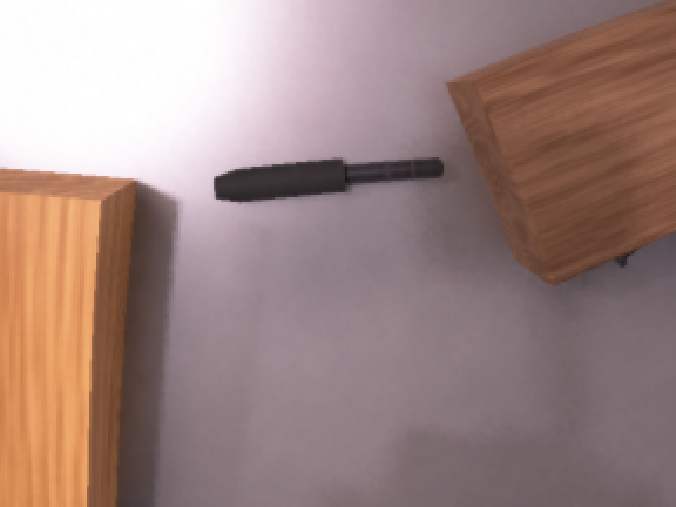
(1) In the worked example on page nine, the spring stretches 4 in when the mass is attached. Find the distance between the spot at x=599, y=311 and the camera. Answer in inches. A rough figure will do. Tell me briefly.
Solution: Estimated at 10 in.
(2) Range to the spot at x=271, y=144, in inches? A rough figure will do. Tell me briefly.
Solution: Roughly 9 in from the viewpoint.
